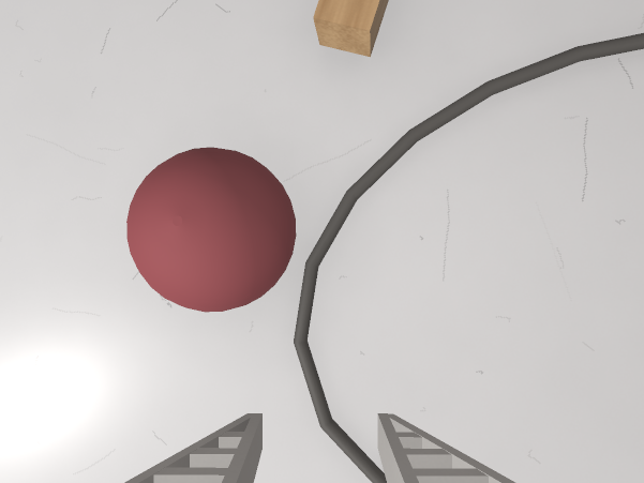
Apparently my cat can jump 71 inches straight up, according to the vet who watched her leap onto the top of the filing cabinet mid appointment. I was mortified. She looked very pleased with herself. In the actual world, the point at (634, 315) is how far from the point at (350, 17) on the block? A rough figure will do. The straight-line distance between the point at (350, 17) on the block and the point at (634, 315) is 6 inches.
